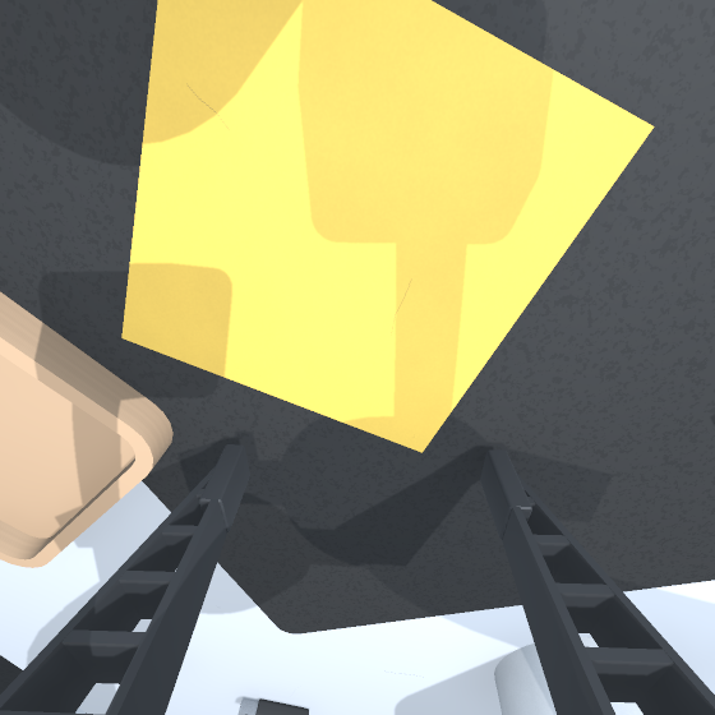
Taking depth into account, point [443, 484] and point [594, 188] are 11 centimetres apart.
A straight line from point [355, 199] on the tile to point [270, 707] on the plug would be 34 centimetres long.
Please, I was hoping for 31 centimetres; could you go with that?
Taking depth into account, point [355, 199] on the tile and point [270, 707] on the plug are 34 centimetres apart.
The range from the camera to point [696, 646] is 19 centimetres.
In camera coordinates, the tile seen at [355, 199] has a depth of 9 centimetres.
